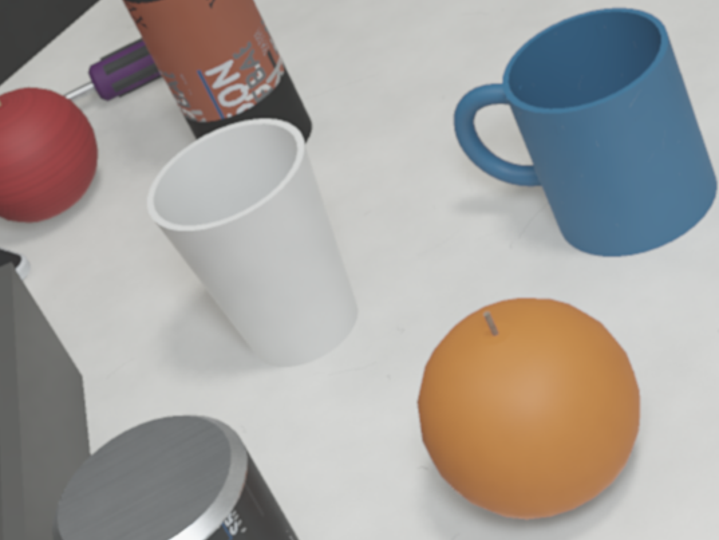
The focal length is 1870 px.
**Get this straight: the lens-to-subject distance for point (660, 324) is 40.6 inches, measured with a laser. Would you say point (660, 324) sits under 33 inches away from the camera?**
no

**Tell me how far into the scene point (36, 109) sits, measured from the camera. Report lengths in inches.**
approximately 51.5 inches

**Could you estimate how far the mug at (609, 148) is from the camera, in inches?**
approximately 40.8 inches

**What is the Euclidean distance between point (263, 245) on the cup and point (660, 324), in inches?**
approximately 8.9 inches

